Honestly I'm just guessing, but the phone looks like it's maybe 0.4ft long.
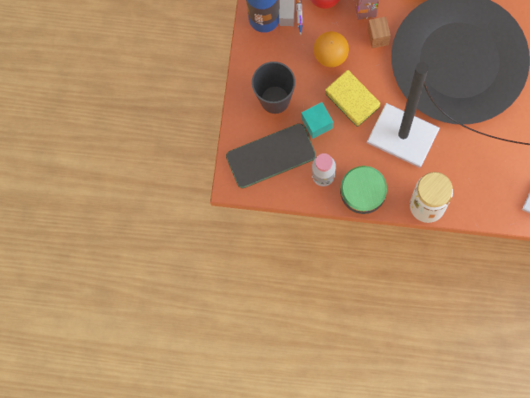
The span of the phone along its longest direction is 0.5ft.
